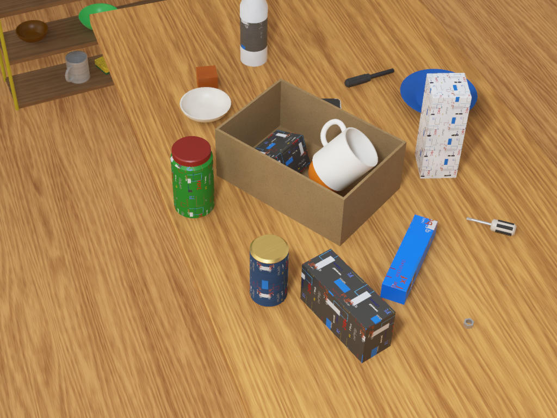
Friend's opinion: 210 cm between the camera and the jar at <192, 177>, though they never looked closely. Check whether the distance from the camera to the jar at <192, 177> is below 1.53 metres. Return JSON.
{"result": false}
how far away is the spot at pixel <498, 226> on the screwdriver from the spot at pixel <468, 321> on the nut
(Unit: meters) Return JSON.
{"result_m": 0.23}
